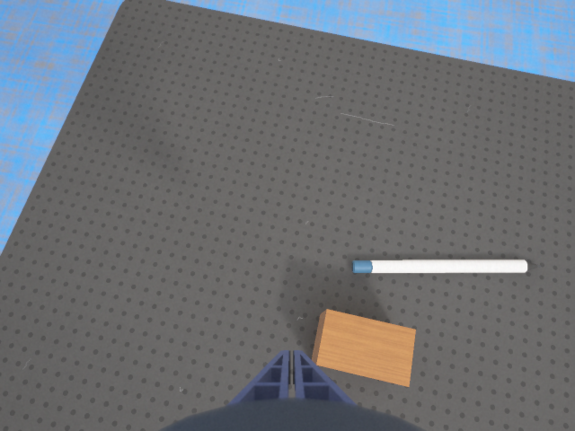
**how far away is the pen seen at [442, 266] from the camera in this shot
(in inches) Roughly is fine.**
11 inches.

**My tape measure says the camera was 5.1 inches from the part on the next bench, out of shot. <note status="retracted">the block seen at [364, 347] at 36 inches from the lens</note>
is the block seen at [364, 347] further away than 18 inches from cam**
No.

